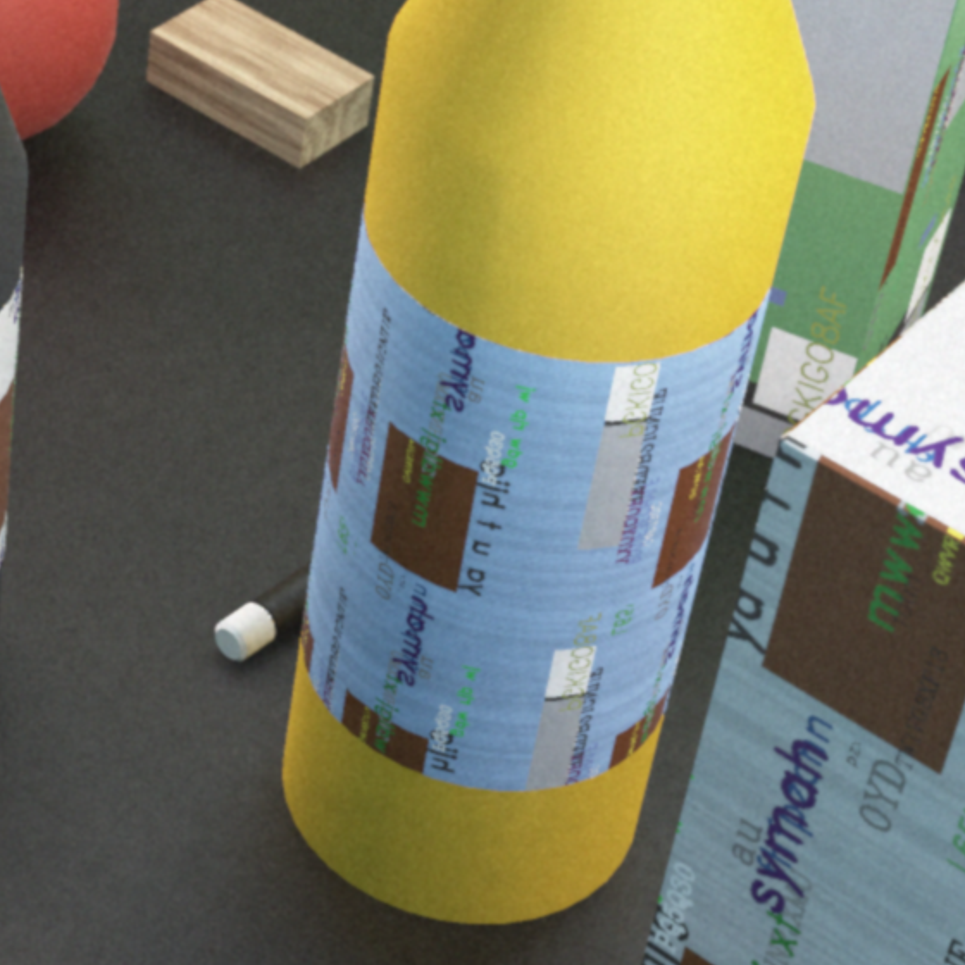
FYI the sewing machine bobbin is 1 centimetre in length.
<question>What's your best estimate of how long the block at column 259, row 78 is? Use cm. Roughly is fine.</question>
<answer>6 centimetres</answer>
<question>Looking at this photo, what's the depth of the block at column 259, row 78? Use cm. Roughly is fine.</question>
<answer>87 centimetres</answer>
